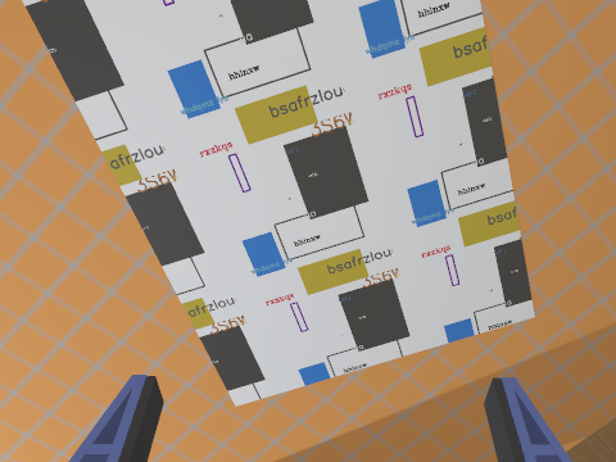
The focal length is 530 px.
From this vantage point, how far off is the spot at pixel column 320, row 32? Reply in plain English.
I'd estimate 264 millimetres.

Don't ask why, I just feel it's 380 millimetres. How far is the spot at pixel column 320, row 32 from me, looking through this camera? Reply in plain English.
I'd say 264 millimetres.

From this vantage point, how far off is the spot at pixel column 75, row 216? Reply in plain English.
The depth is 303 millimetres.

